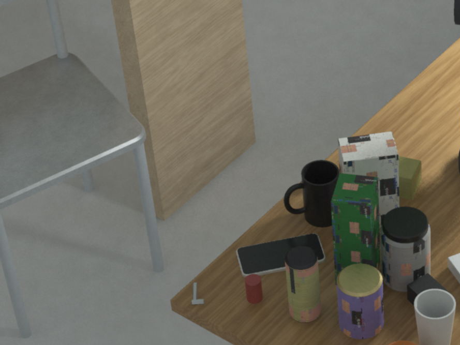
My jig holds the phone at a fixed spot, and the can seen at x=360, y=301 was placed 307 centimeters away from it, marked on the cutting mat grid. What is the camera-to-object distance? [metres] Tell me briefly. 3.07m.
